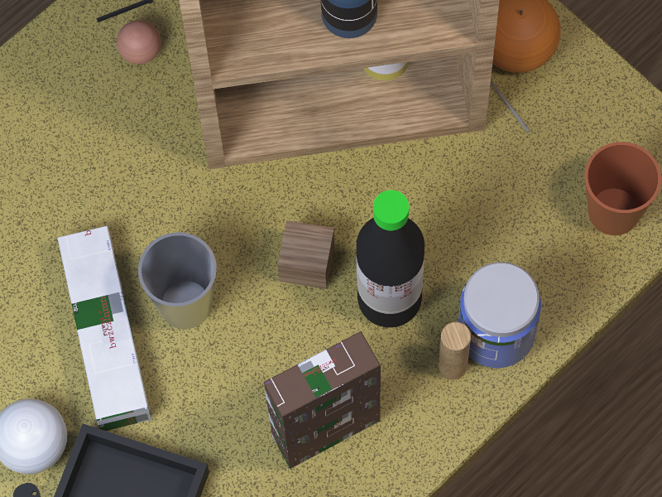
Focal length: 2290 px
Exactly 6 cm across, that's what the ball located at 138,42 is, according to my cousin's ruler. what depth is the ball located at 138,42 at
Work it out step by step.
Real span ≈ 6.0 cm, as given
Opposite edges: (117, 42), (160, 42)
Span in pixels = 160 - 117 = 43 px
Depth = focal length × real span / span in pixels = 2290 × 6.0 / 43 = 319.5 cm
